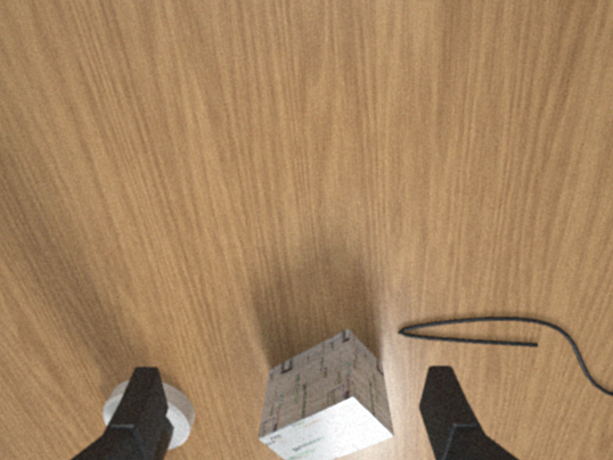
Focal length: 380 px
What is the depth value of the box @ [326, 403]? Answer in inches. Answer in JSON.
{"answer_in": 11}
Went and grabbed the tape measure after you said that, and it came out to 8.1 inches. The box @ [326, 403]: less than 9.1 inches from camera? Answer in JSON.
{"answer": true}
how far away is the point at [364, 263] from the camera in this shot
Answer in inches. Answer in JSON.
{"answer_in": 8.6}
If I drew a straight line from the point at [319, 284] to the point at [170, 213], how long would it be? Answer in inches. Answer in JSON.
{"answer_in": 3.7}
